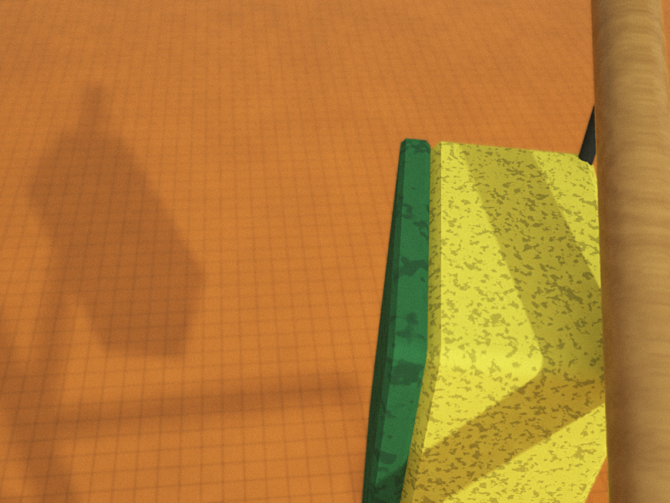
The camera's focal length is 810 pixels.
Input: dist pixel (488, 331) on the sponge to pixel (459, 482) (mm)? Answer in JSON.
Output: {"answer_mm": 33}
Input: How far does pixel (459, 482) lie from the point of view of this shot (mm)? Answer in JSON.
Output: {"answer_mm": 142}
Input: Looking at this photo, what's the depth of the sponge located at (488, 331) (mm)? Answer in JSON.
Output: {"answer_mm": 125}
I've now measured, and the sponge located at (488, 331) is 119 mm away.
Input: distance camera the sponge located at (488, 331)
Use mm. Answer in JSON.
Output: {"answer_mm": 119}
